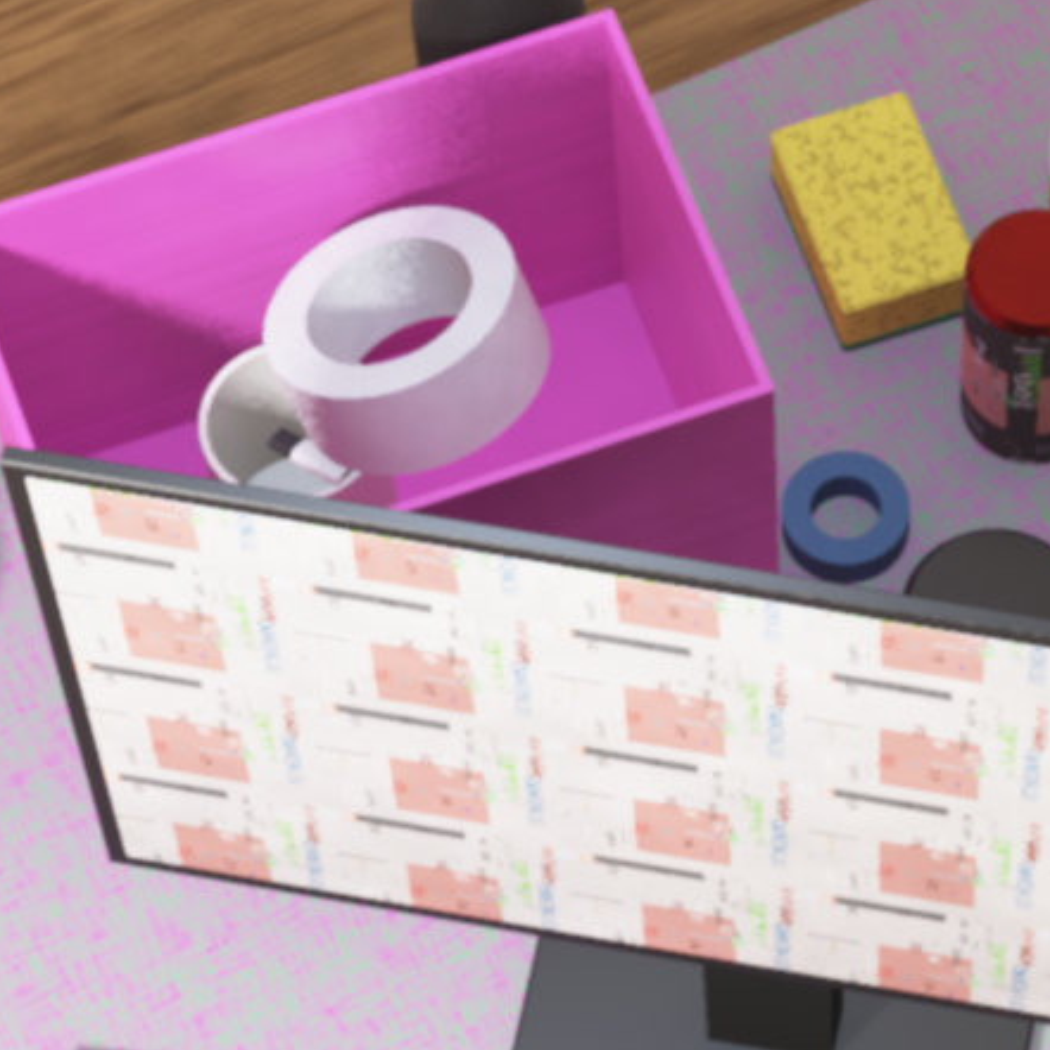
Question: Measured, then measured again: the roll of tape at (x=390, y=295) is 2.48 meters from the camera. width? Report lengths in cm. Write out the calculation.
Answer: Distance = 248.0 cm, as given
Edges: (291, 400), (524, 283)
Apparent span = √((524 - 291)² + (400 - 283)²) = 261 px
Focal length ≈ 5850 px
Real span = distance × apparent span / focal length = 248.0 × 261 / 5850 = 11.1 cm
